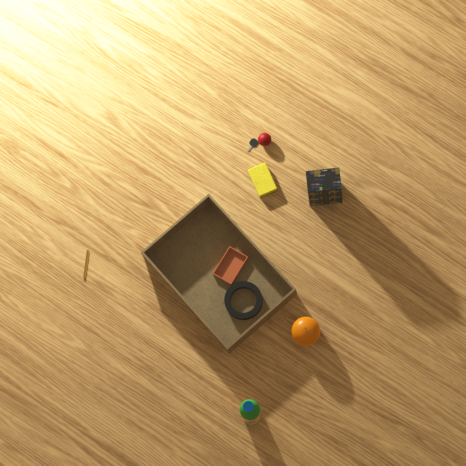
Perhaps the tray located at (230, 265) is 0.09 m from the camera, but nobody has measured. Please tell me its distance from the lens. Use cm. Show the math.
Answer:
Actual size ~ 6.4 cm
Opposite edges: (220, 259), (239, 271)
Size in the image = sqrt((239 - 220)**2 + (271 - 259)**2) = 22 px
Focal length ~ 1790 px
Depth = focal length * actual size / size in the image = 1790 * 6.4 / 22 = 520.7 cm
